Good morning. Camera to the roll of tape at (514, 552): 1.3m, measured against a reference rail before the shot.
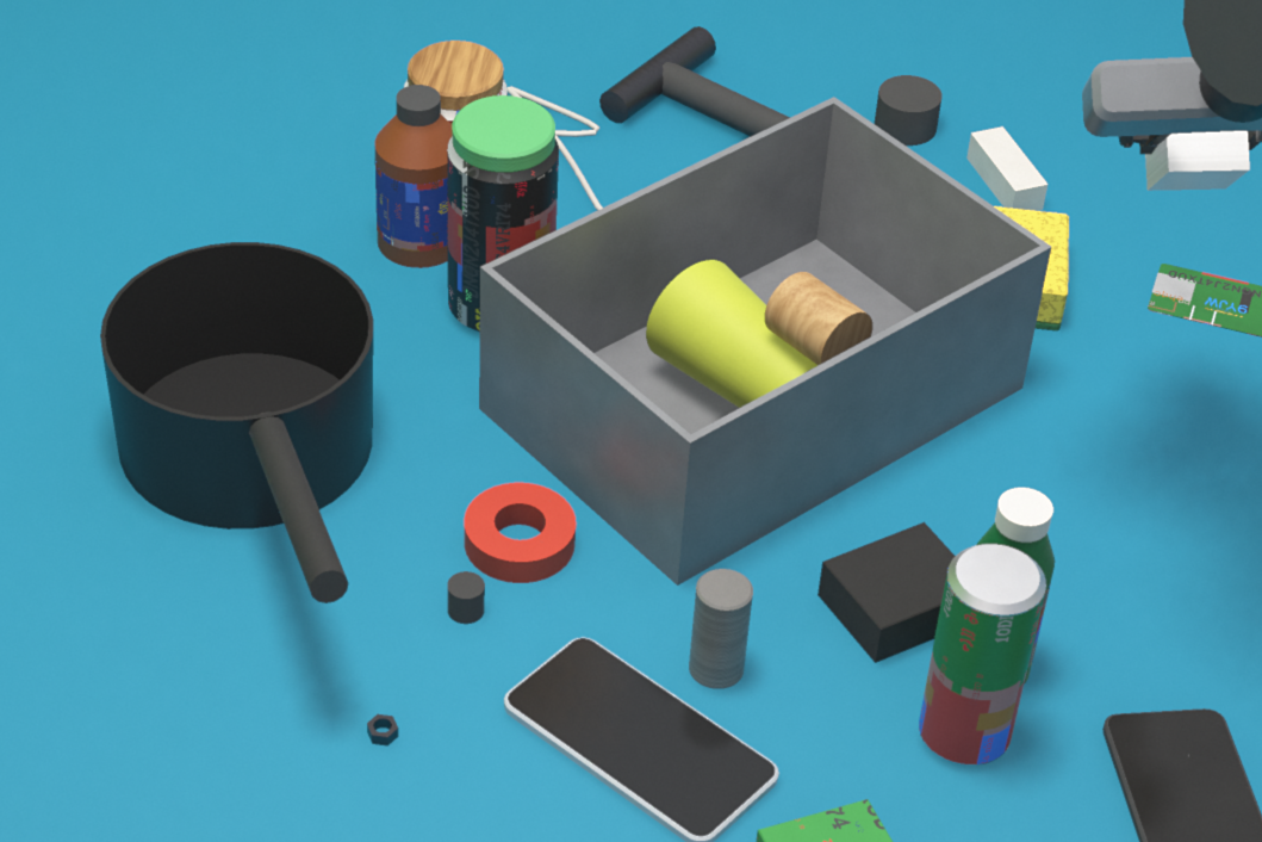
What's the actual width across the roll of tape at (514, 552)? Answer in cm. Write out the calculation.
Depth = 130.0 cm, as given
Edges: (464, 533), (574, 533)
Apparent size = 574 - 464 = 110 px
Focal length ~ 2580 px
Physical size = depth * apparent size / focal length = 130.0 * 110 / 2580 = 5.5 cm
